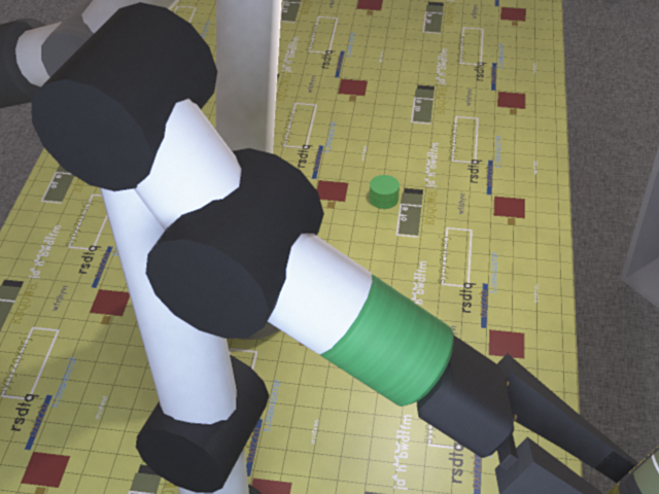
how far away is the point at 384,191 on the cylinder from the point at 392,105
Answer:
19.1 cm
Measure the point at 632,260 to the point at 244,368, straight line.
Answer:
153.6 cm
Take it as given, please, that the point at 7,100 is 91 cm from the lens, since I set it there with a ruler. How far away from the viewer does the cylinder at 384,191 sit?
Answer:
115 cm
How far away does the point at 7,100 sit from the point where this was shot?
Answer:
91 cm
